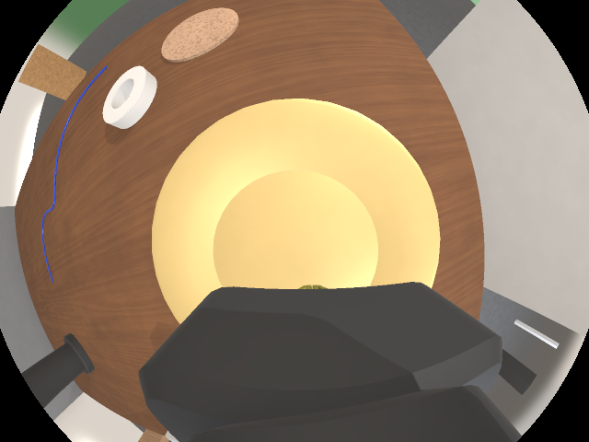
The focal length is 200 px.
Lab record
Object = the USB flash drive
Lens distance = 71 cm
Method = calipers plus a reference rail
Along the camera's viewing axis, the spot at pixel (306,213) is 12 cm out.
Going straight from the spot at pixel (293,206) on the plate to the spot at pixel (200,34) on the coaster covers 19 cm.
